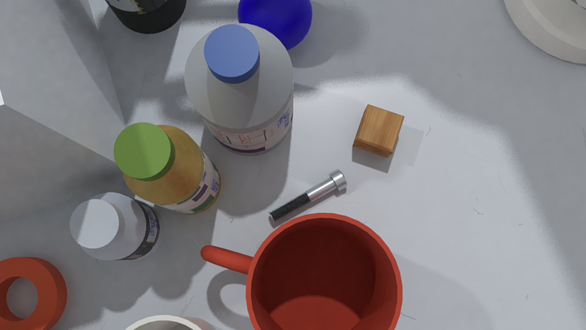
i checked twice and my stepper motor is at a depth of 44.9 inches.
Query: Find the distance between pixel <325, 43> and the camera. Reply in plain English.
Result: I'd say 18.7 inches.
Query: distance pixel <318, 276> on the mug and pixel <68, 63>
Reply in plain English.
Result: Somewhere around 9 inches.
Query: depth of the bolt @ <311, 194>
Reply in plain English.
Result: Depth: 17.5 inches.
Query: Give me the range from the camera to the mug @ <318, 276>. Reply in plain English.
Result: It's roughly 17.5 inches from the lens.
